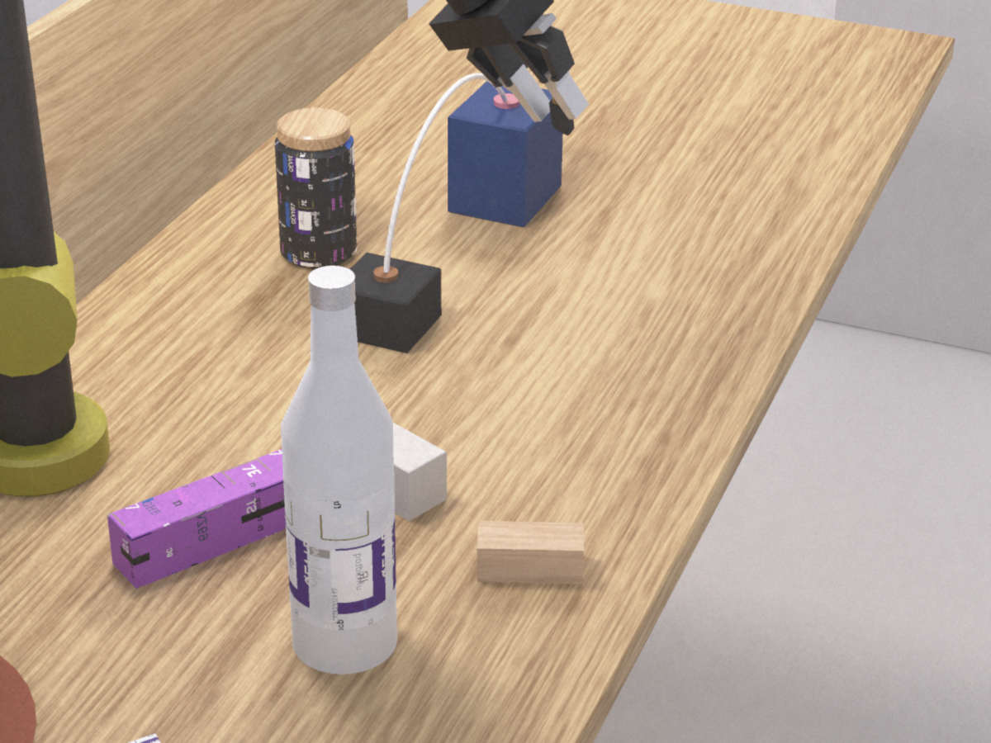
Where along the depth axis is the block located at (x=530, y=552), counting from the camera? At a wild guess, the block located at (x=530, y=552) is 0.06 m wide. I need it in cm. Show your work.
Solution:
True span ≈ 4.6 cm
Edge pixels: (529, 582), (531, 521)
Apparent span = √((531 - 529)² + (582 - 521)²) = 61 px
Focal length ≈ 2030 px
Distance from the camera = focal length × true span / apparent span = 2030 × 4.6 / 61 = 153.1 cm
